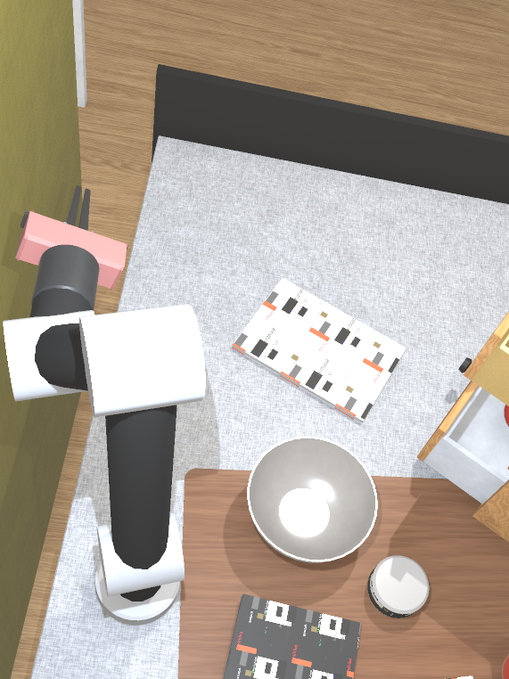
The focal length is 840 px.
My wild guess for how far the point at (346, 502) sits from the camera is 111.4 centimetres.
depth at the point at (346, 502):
126.7 centimetres
